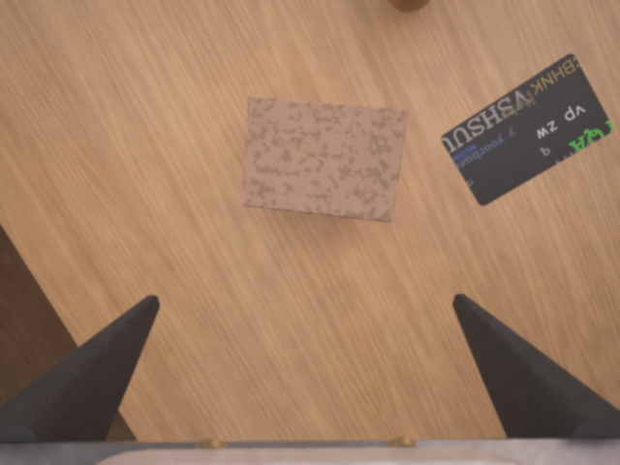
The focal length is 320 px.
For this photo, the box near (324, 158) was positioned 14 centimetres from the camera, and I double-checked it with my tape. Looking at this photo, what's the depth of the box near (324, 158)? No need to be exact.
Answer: 14 centimetres
